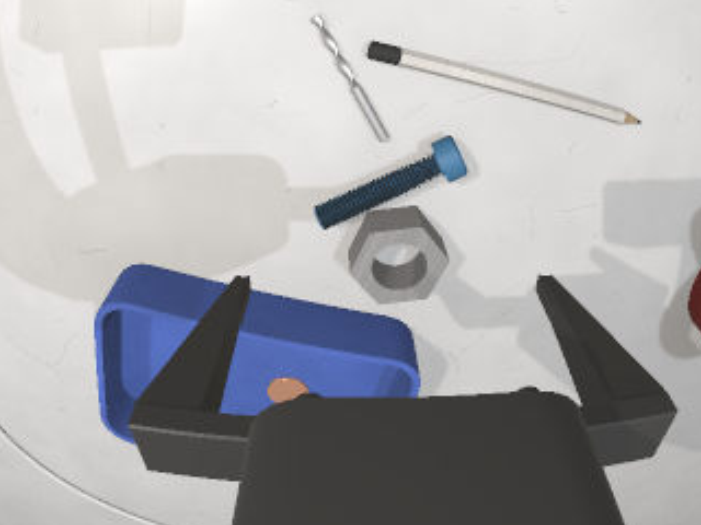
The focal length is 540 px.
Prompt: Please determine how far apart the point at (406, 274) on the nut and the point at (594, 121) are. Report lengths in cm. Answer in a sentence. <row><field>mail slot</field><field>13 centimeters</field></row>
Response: The 3D distance between the point at (406, 274) on the nut and the point at (594, 121) comes to 11.3 centimeters.

